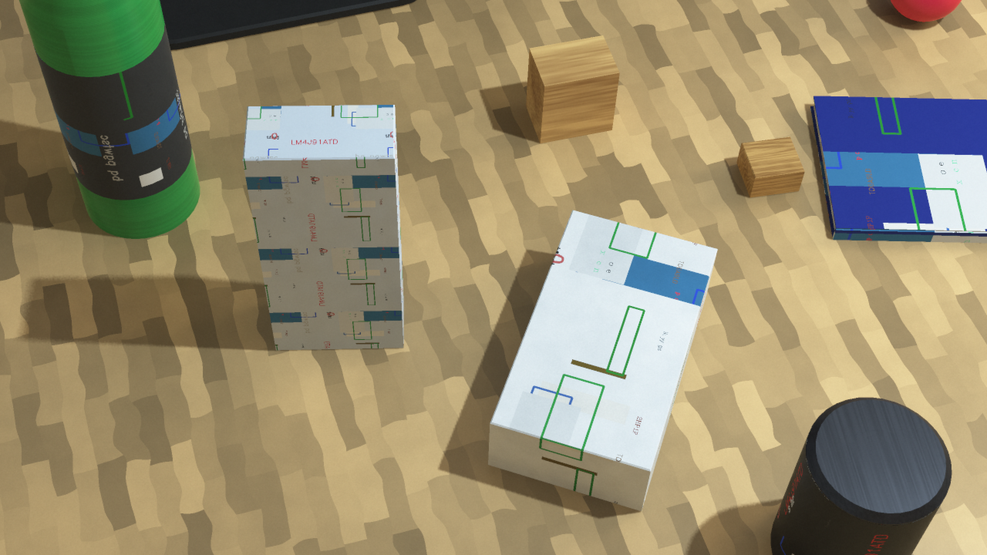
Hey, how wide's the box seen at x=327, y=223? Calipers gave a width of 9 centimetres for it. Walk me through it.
Physical size: about 9.0 cm (as stated)
Answer: 9.0 cm
